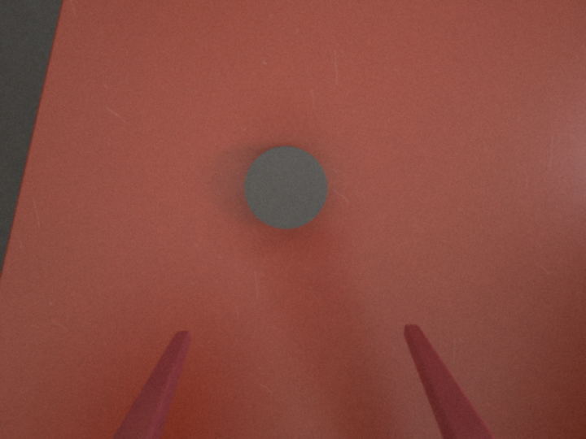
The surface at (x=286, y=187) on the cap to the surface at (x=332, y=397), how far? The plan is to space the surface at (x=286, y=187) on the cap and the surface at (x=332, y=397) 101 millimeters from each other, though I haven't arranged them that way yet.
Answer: 175 millimeters
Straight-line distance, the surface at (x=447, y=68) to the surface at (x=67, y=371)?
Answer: 355 millimeters
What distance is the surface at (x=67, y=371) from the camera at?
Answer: 296 millimeters
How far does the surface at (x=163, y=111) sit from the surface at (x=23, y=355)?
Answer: 215 millimeters
